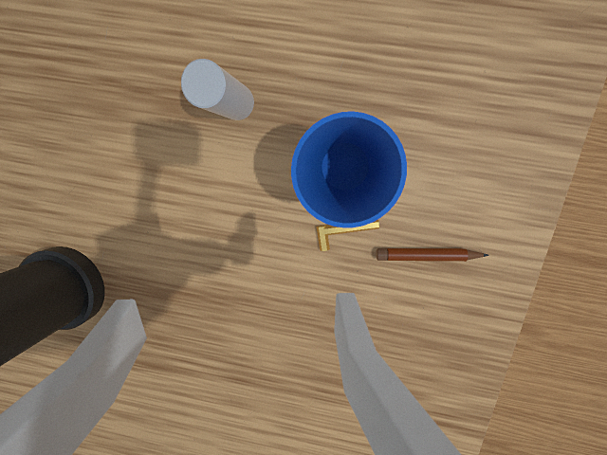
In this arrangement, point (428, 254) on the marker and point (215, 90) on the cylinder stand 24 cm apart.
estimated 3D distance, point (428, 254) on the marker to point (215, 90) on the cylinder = 24 cm
